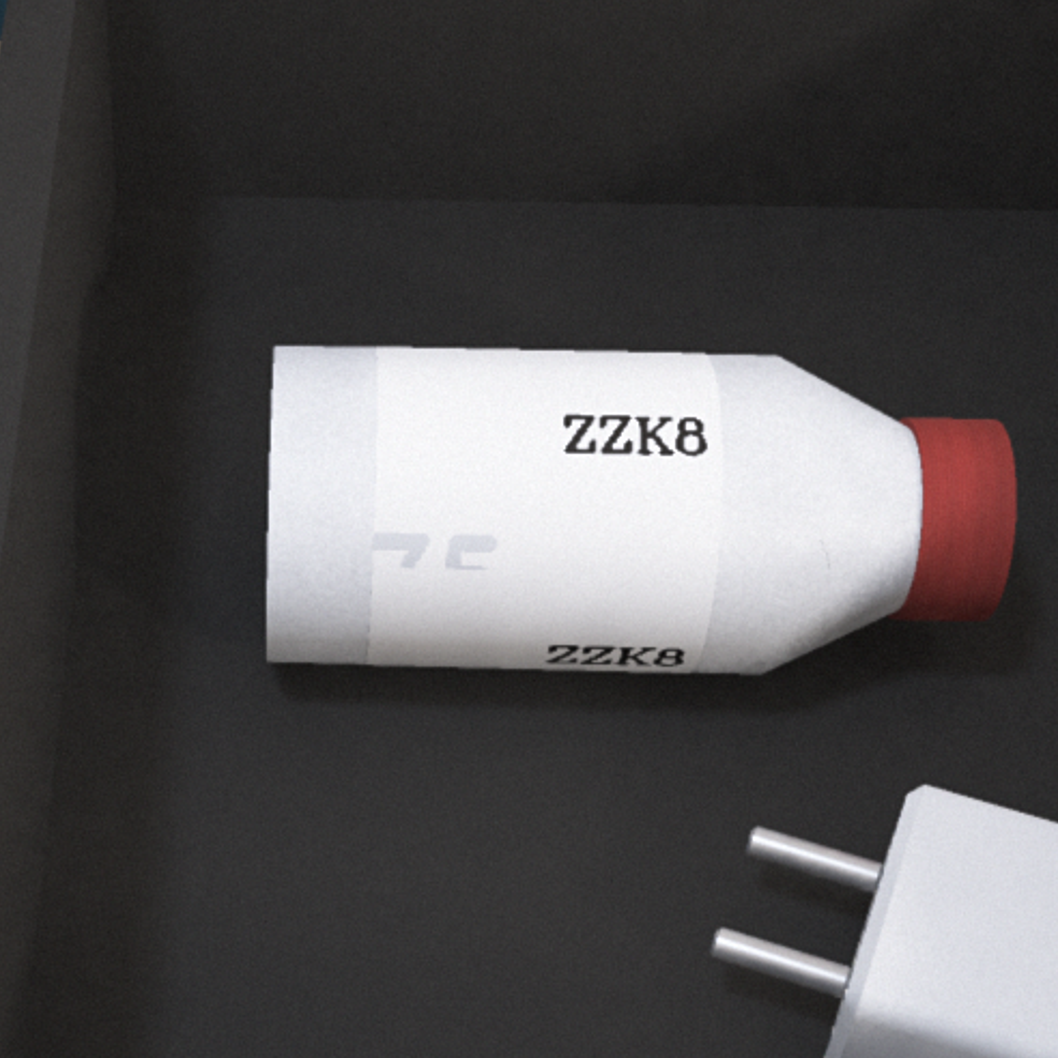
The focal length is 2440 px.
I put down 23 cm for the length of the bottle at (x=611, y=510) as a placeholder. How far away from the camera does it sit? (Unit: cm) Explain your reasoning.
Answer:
Real size ≈ 10.7 cm
Edge pixels: (270, 504), (1014, 519)
Size in pixels = sqrt((1014 - 270)^2 + (519 - 504)^2) = 744 px
Distance = focal length * real size / size in pixels = 2440 * 10.7 / 744 = 35.1 cm
